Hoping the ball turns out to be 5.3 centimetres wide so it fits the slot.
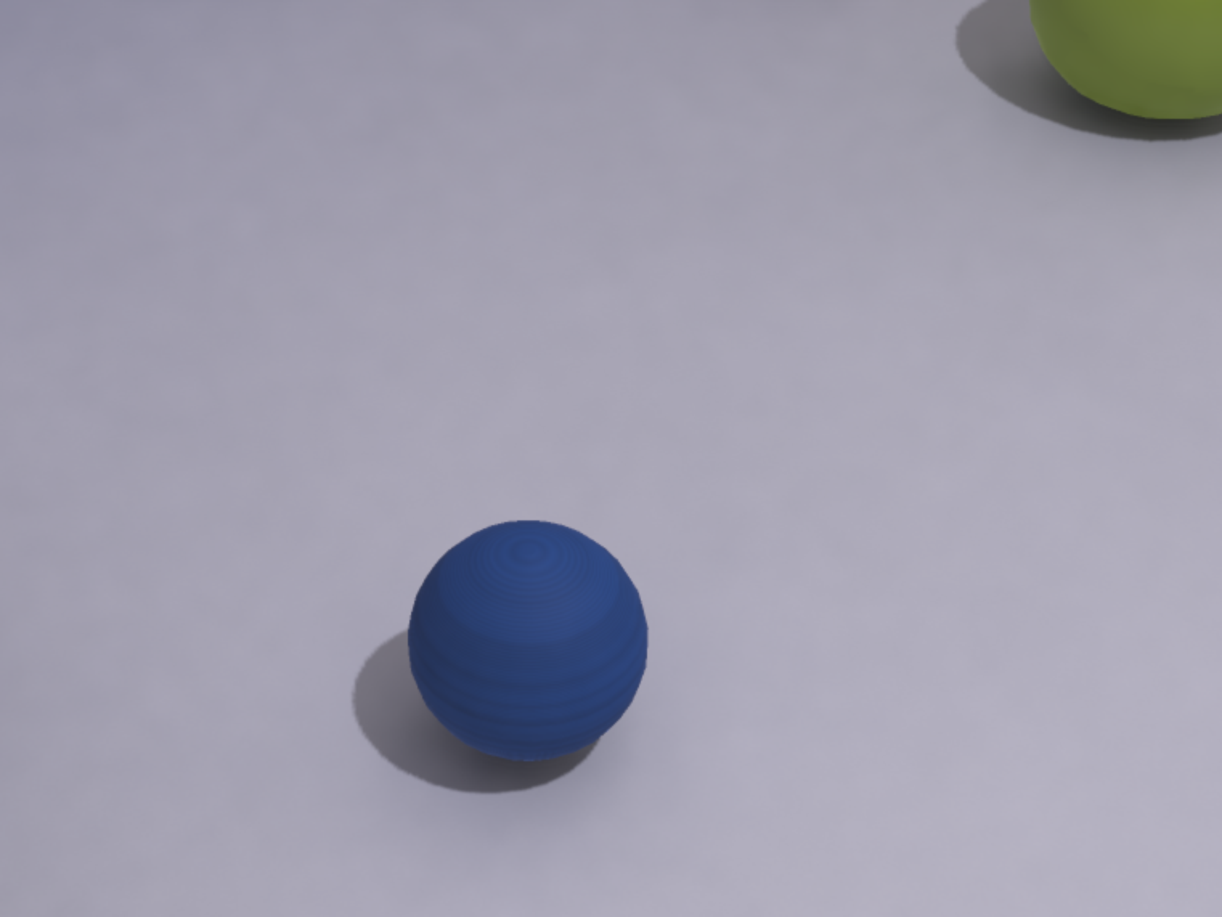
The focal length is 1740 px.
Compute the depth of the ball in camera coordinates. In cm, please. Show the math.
Actual size: about 4.1 cm
Endpoints: (408, 640), (646, 640)
Size in the image = 646 - 408 = 238 px
Distance = focal length * actual size / size in the image = 1740 * 4.1 / 238 = 30.0 cm
